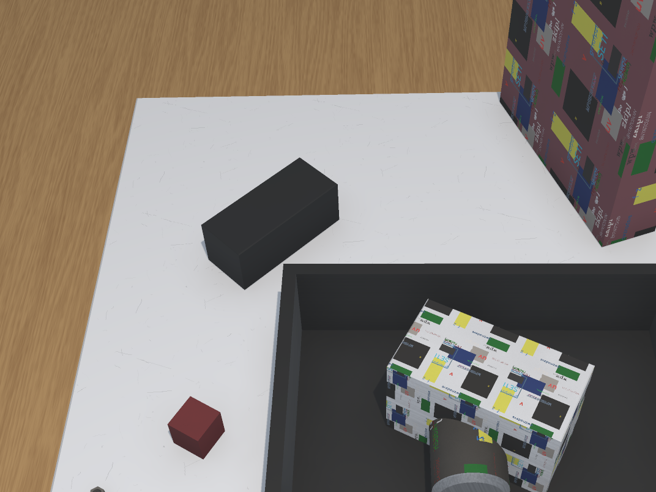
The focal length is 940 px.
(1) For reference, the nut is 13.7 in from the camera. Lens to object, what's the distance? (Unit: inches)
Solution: 13.7
